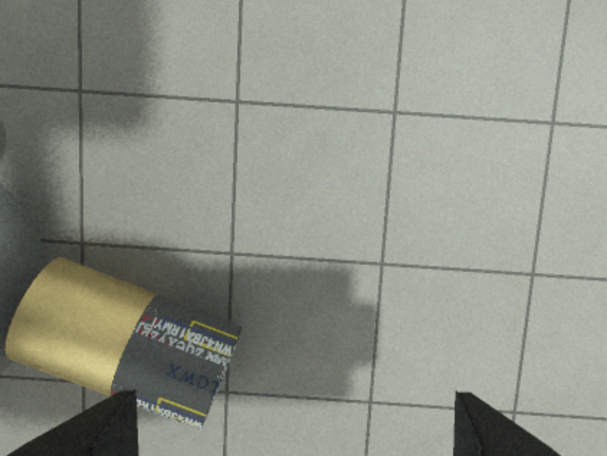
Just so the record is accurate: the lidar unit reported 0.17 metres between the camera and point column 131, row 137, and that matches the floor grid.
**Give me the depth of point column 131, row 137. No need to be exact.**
0.17 metres.

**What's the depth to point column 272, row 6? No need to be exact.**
0.16 metres.

